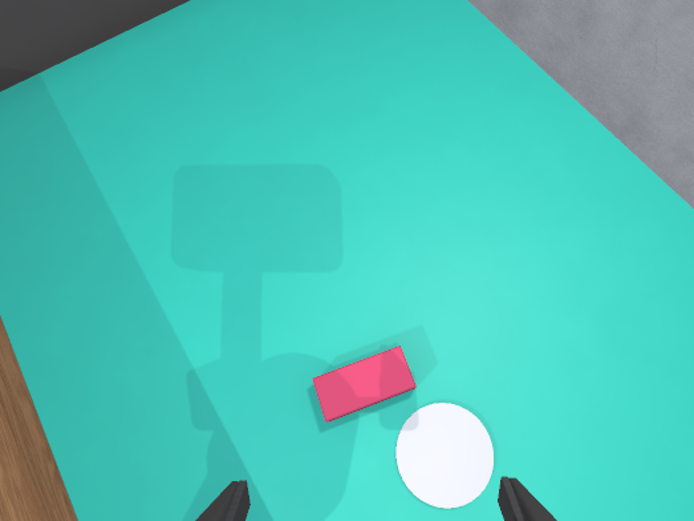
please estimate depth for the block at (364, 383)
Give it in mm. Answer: 381
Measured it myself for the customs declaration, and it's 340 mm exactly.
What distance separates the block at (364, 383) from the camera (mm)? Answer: 340
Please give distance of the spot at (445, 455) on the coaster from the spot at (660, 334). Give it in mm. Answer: 227
